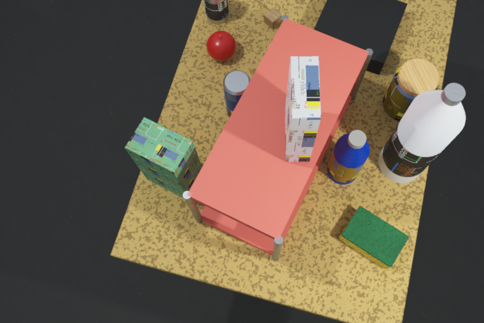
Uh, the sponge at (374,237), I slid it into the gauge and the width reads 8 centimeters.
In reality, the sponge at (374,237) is 8 centimeters wide.
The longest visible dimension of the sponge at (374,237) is 11.4 centimeters.
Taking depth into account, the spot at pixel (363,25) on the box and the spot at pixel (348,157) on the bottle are 37.3 centimeters apart.
